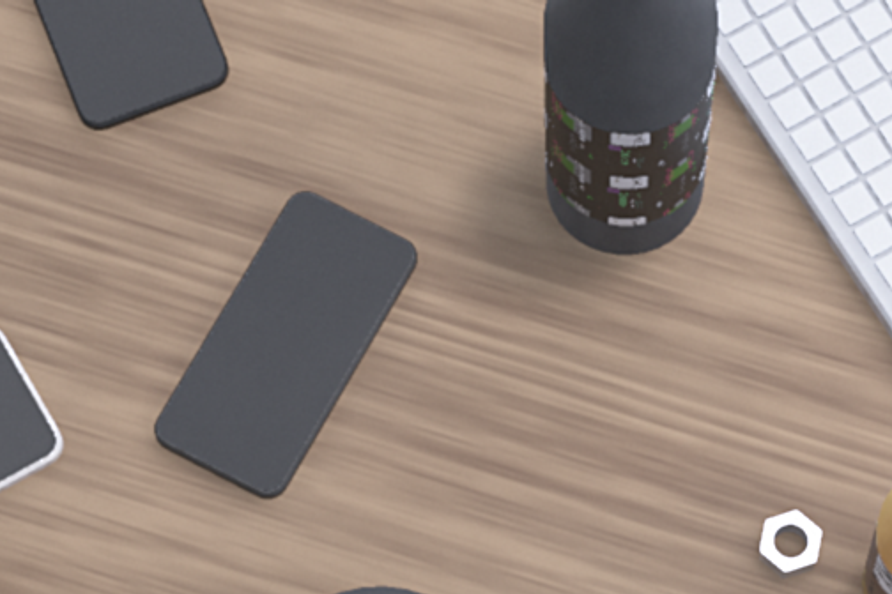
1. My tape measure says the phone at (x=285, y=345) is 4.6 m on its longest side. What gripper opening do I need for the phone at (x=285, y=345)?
The phone at (x=285, y=345): about 0.07 m.
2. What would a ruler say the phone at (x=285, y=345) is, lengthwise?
4.6 m can't be right. It looks like about 0.14 m.
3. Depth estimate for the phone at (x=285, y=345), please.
The phone at (x=285, y=345) sits about 1.74 m away.
